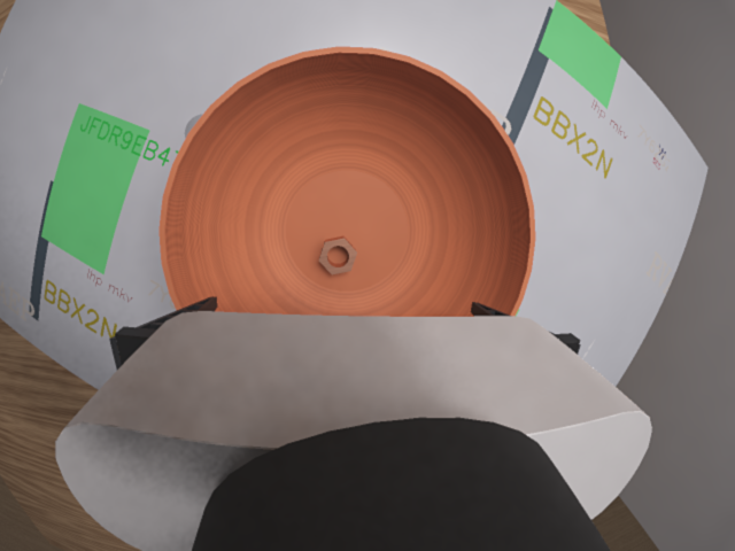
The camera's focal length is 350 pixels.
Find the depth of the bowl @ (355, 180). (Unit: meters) The depth is 0.196 m.
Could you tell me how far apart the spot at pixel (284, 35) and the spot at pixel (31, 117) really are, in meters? They're about 0.208 m apart.
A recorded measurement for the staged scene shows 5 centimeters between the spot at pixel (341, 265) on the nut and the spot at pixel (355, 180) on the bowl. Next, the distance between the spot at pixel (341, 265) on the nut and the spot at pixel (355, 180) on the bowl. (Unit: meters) 0.05 m
